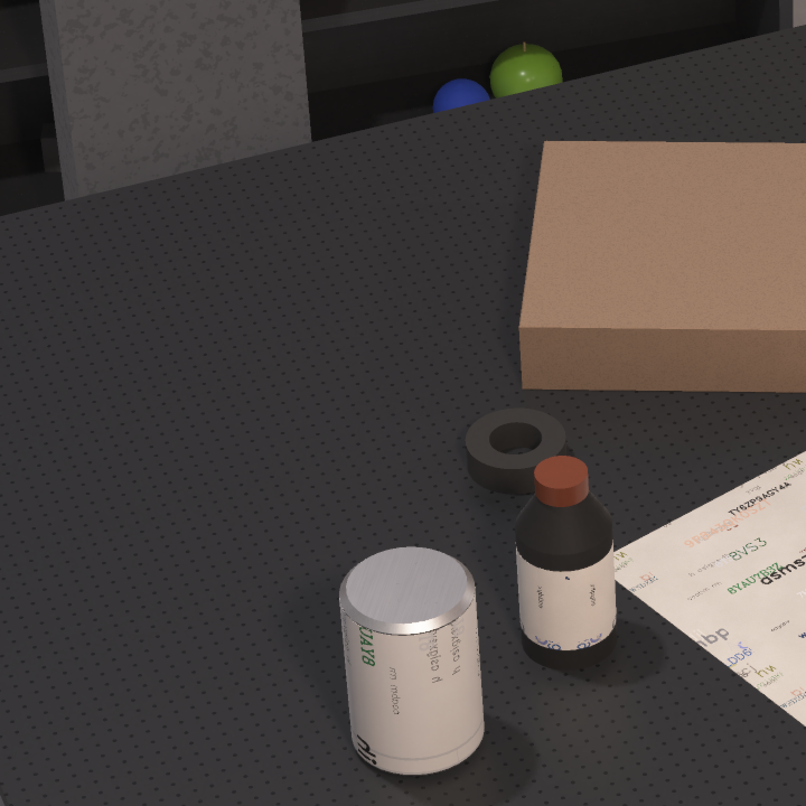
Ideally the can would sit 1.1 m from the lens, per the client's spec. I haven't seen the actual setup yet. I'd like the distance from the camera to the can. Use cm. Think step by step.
True span ≈ 12.7 cm
Opposite edges: (404, 547), (419, 776)
Apparent span = √((419 − 404)² + (776 − 547)²) = 229 px
Focal length ≈ 4450 px
Depth = focal length × true span ÷ apparent span = 4450 × 12.7 ÷ 229 = 246.8 cm
